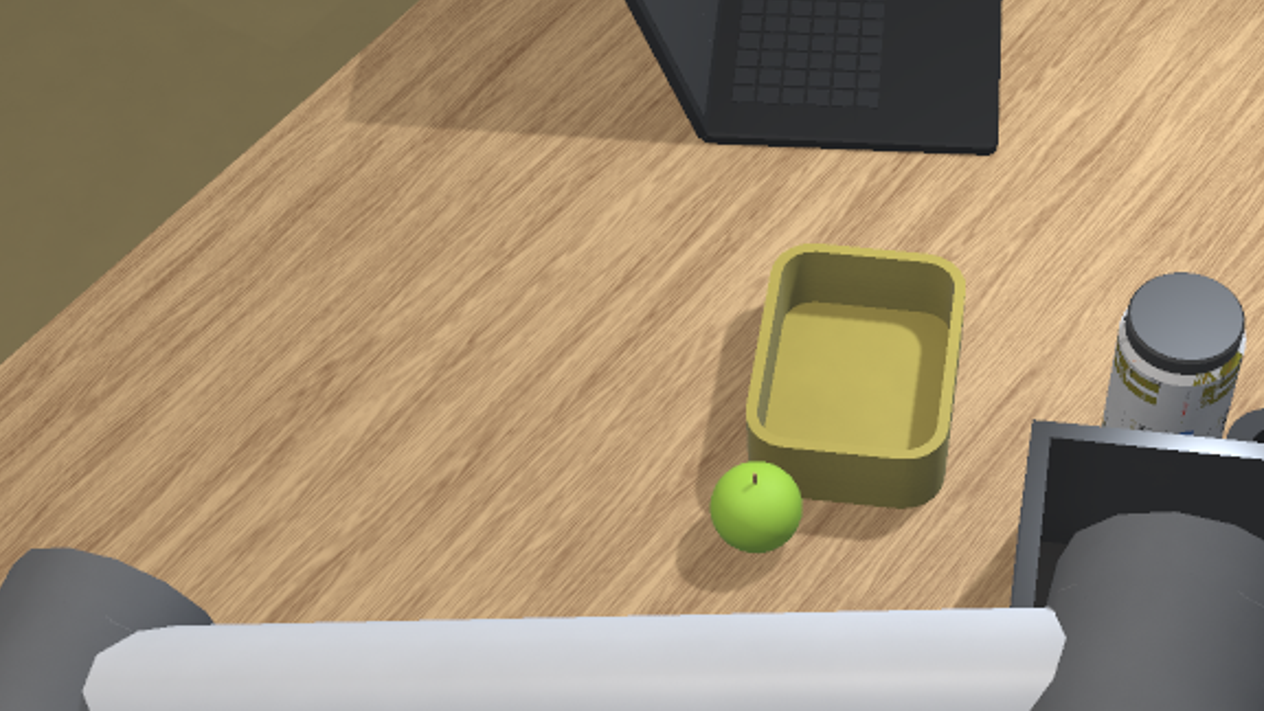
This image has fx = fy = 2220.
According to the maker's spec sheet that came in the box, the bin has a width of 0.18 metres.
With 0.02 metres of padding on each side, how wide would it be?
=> That would be 0.22 metres.
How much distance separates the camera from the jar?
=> The depth is 1.73 metres.
